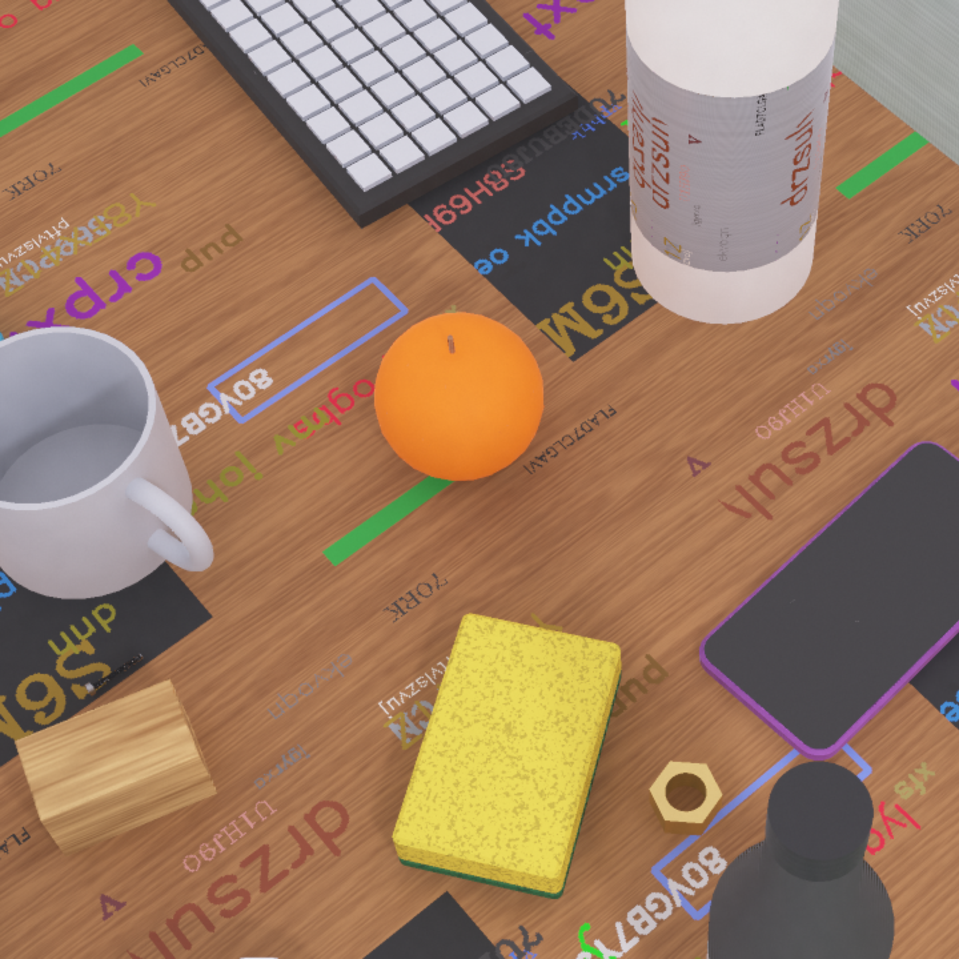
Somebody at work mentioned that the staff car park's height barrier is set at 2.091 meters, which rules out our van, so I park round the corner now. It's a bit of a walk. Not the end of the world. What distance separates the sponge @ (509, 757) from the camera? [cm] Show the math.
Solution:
True size ≈ 10.7 cm
Opposite edges: (473, 881), (541, 629)
Size in the image = √((541 − 473)² + (881 − 629)²) = 261 px
Focal length ≈ 1980 px
Depth = focal length × true size ÷ size in the image = 1980 × 10.7 ÷ 261 = 81.2 cm
